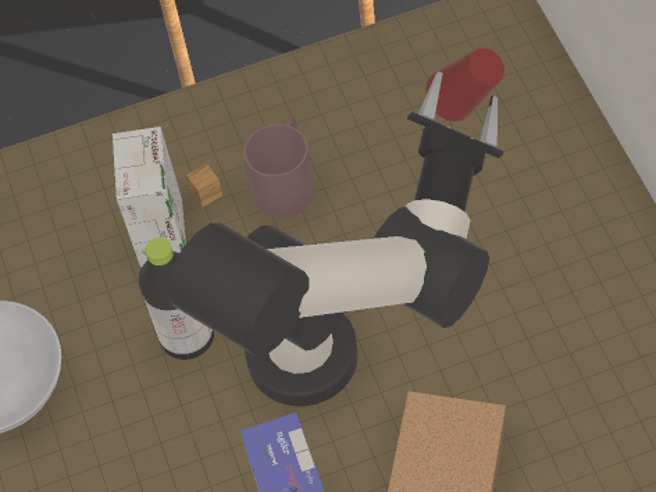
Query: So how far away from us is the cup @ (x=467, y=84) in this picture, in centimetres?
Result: 195 centimeters
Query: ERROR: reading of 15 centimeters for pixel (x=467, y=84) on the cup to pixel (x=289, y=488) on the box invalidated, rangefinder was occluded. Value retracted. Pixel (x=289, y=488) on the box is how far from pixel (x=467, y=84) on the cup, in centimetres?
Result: 57 centimeters
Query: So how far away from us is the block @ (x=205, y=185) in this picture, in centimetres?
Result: 207 centimeters
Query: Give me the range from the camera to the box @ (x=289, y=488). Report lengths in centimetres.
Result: 169 centimeters
